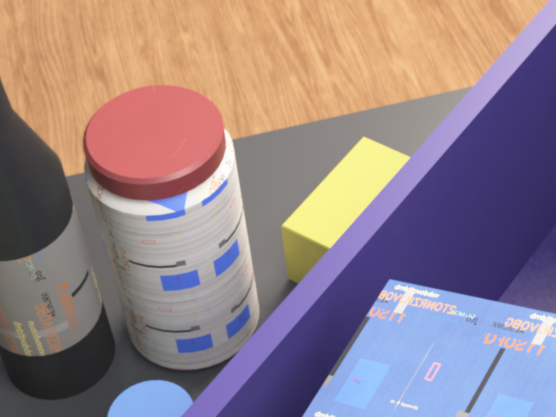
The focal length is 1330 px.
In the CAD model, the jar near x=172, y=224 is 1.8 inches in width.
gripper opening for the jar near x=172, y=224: 1.8 inches.
